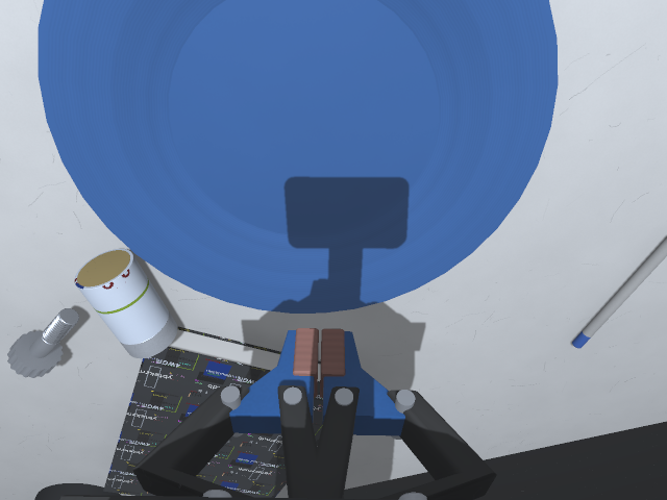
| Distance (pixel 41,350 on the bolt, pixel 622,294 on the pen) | 376 millimeters |
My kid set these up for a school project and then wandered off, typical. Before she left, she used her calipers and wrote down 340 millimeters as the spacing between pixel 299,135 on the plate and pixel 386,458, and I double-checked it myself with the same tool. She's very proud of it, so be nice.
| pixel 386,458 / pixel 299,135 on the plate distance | 340 millimeters |
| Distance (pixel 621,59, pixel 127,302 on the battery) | 275 millimeters |
